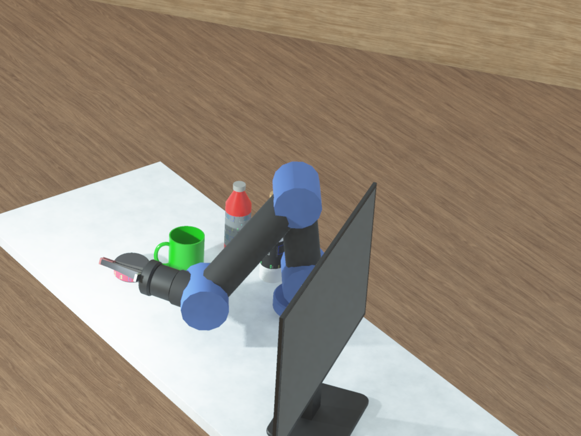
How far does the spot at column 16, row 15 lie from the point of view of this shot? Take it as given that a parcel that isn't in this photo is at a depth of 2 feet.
23.9 feet.
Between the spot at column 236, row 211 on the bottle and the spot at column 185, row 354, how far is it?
1.5 feet.
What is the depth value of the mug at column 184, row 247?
14.8 feet.
